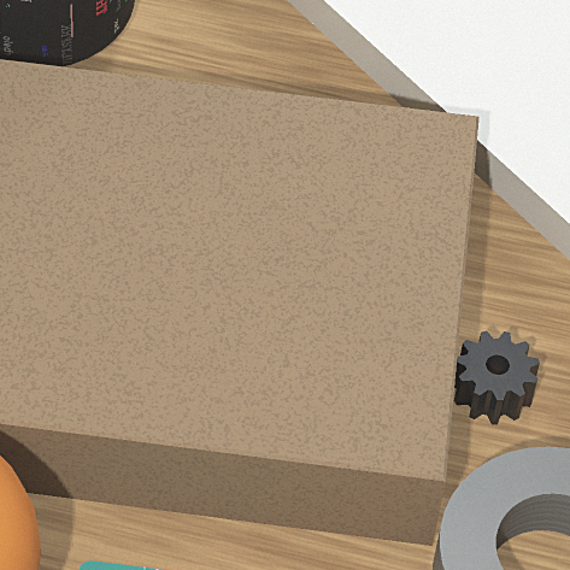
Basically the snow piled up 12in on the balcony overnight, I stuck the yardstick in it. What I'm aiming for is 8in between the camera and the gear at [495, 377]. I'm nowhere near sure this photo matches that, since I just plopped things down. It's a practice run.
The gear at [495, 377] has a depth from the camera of 25in.
